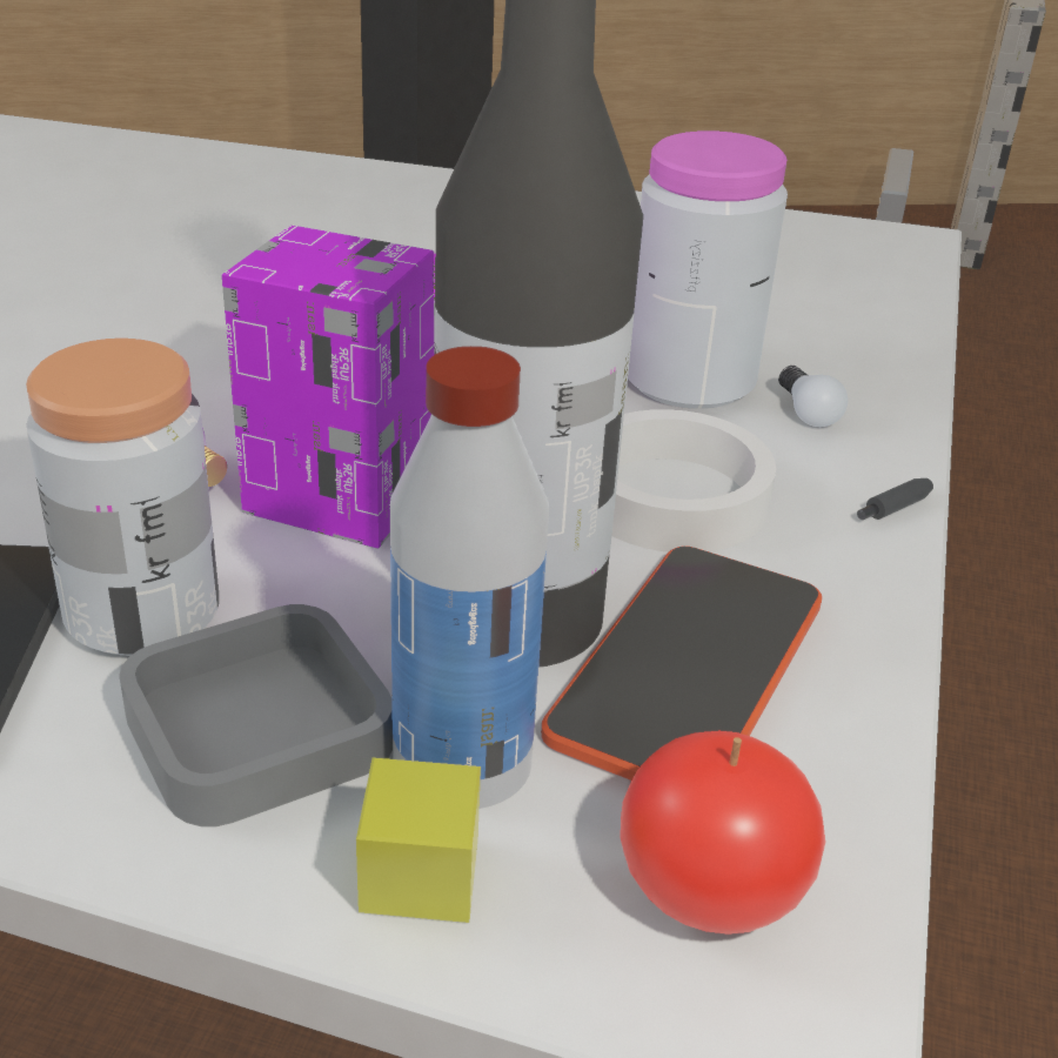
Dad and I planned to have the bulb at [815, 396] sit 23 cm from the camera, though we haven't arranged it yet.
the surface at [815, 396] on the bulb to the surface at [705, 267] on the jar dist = 9 cm
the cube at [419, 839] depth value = 44 cm
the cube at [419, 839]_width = 4 cm
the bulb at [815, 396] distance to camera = 72 cm
